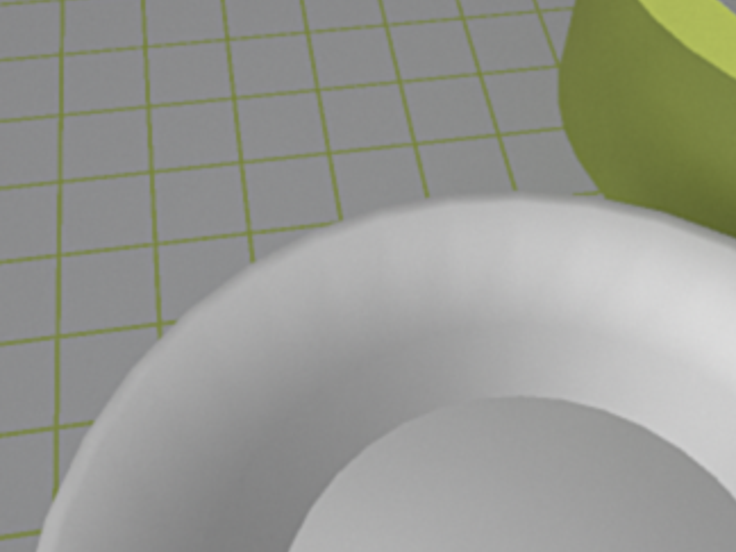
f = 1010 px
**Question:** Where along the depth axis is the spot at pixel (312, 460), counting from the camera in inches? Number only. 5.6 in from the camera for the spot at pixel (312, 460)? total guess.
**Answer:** 6.8

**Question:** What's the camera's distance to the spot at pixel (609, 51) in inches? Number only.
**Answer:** 7.5

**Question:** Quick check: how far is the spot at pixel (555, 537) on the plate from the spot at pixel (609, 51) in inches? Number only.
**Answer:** 3.6

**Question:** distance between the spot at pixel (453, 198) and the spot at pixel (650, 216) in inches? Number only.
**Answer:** 1.4

